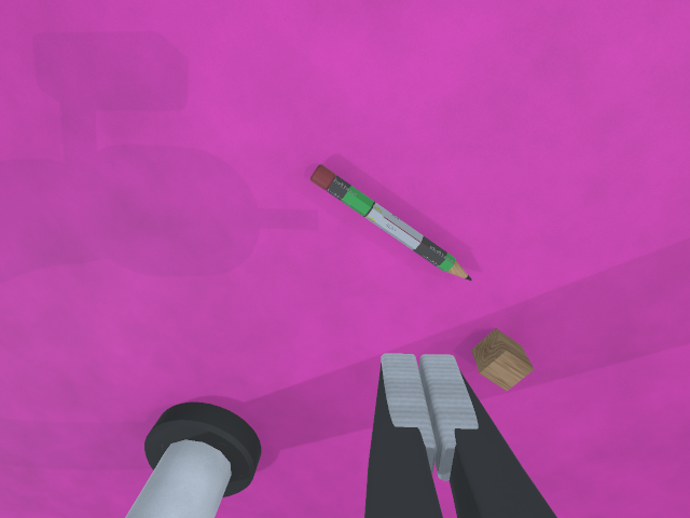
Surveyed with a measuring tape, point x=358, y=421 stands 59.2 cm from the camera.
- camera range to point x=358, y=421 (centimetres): 59.2
